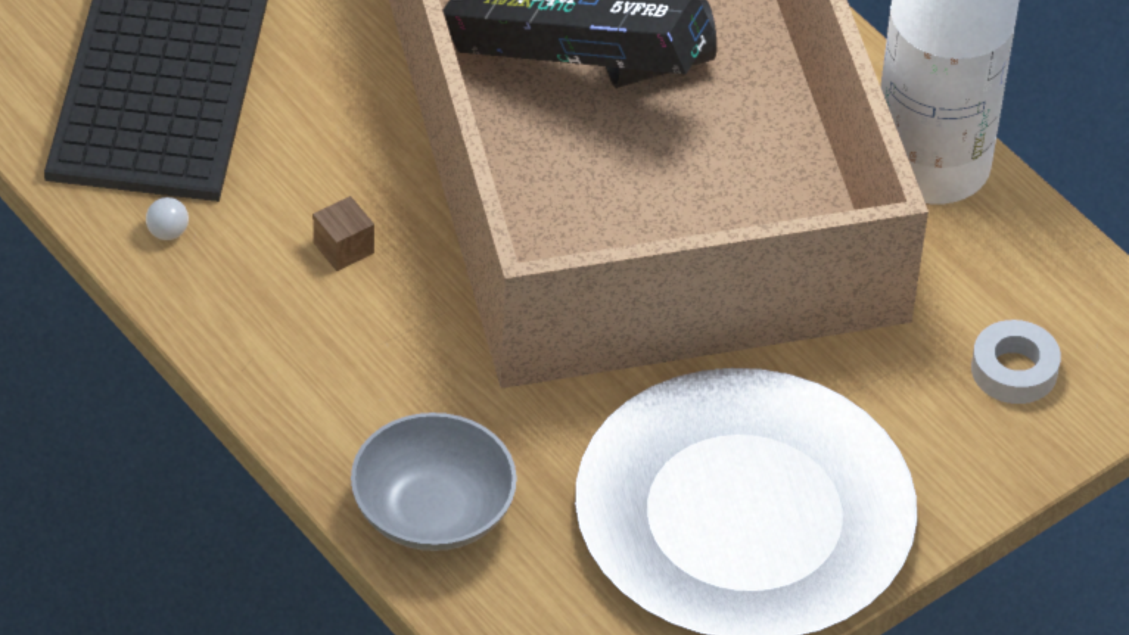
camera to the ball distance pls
304 centimetres
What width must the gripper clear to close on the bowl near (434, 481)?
11 centimetres
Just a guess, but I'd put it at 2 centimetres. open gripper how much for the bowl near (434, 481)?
11 centimetres
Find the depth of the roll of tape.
295 centimetres
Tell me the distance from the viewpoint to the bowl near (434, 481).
291 centimetres
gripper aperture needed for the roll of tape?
6 centimetres
